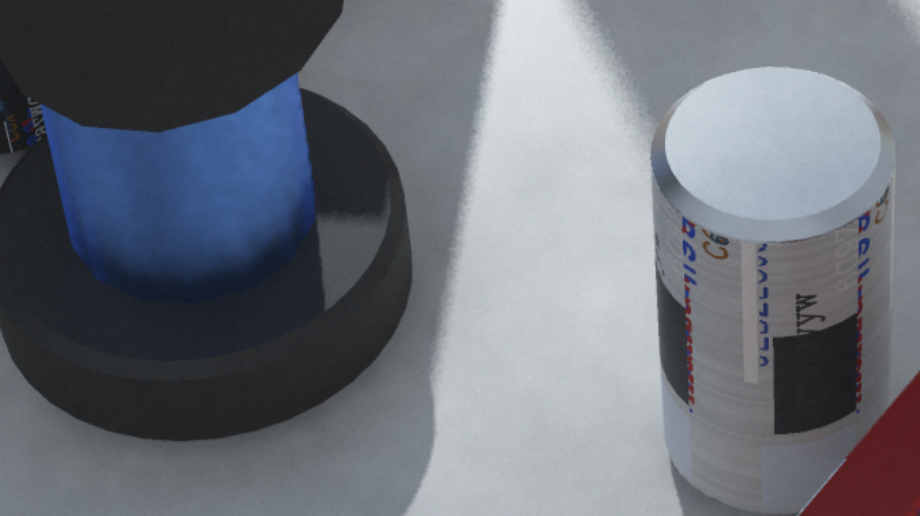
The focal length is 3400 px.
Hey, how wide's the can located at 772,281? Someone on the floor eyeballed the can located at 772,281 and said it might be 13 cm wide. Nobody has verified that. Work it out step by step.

Depth ≈ 93.0 cm
Opposite edges: (657, 290), (892, 290)
Size in the image = 892 − 657 = 235 px
Physical size = depth × size in the image ÷ focal length = 93.0 × 235 ÷ 3400 = 6.4 cm
